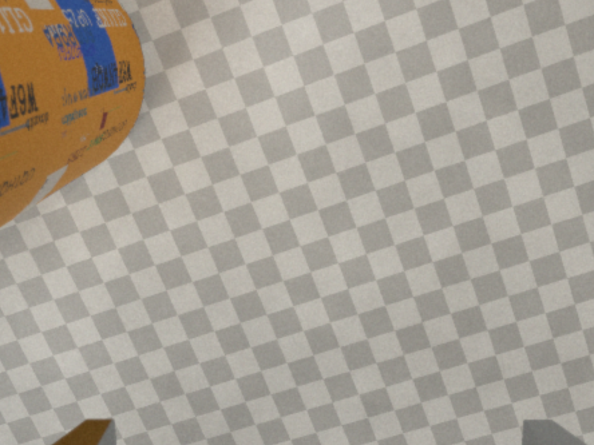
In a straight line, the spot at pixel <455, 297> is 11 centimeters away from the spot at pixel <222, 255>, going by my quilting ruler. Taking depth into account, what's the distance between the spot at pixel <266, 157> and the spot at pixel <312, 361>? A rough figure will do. ~10 centimeters
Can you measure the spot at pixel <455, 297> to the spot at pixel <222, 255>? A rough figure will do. 11 centimeters
